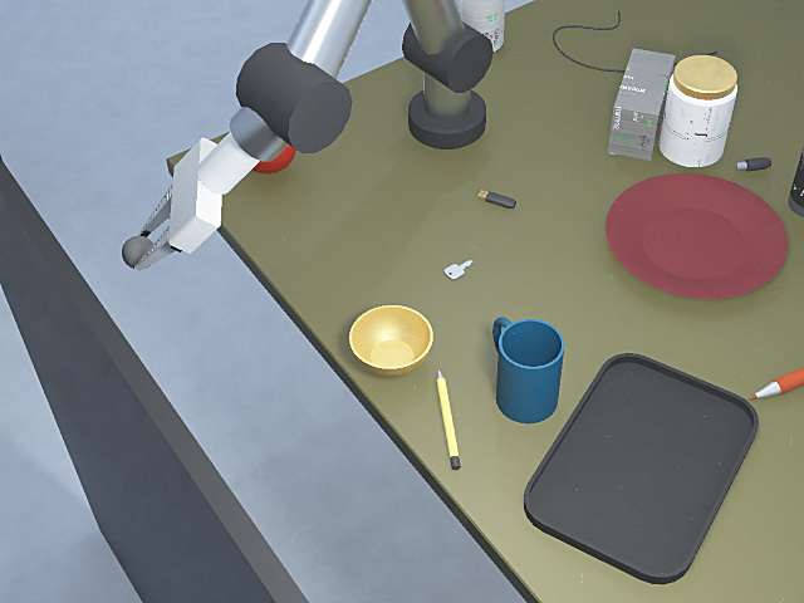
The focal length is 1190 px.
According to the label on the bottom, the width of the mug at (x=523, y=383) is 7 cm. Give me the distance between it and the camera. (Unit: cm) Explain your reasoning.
Physical span ≈ 7.0 cm, as given
Edge pixels: (498, 369), (560, 369)
Span in pixels = 560 − 498 = 62 px
Distance = focal length × physical span / span in pixels = 1190 × 7.0 / 62 = 134.4 cm
